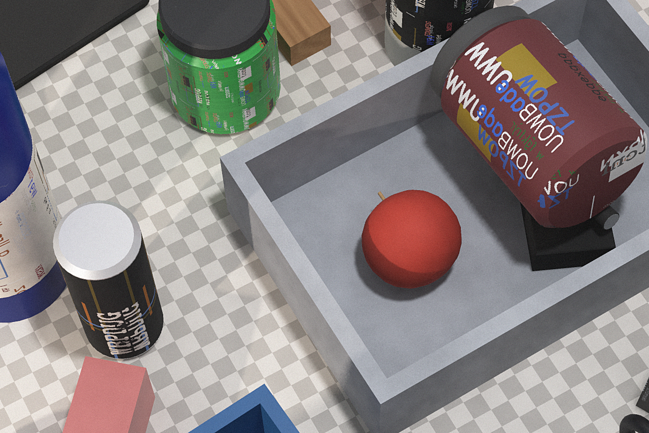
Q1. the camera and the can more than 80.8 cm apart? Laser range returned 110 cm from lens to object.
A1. yes

